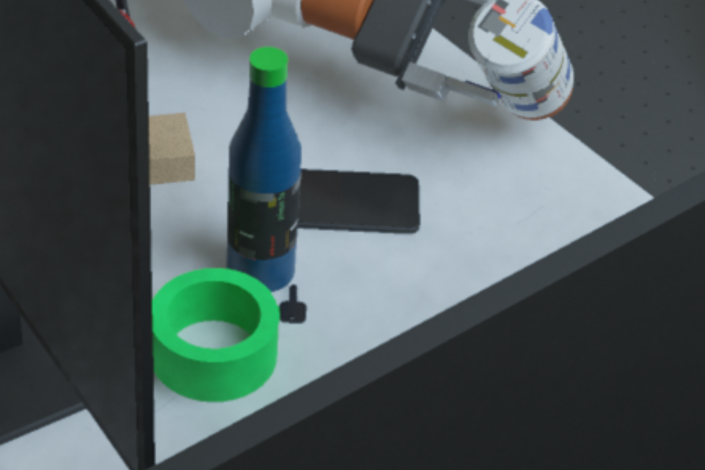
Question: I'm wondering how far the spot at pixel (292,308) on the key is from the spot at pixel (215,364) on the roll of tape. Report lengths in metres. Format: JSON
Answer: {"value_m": 0.13}

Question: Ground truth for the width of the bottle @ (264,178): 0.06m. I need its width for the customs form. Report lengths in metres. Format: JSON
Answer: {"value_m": 0.06}

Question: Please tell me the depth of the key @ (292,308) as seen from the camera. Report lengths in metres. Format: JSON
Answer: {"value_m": 1.58}

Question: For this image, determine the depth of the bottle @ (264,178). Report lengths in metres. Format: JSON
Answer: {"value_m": 1.5}

